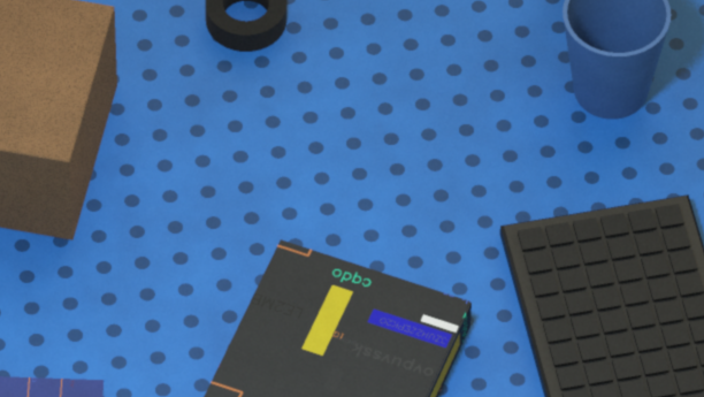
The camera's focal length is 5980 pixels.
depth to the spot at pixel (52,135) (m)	3.95
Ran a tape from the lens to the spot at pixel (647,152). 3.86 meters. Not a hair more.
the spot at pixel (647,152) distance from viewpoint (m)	3.86
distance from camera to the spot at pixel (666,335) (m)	3.76
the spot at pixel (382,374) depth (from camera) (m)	3.72
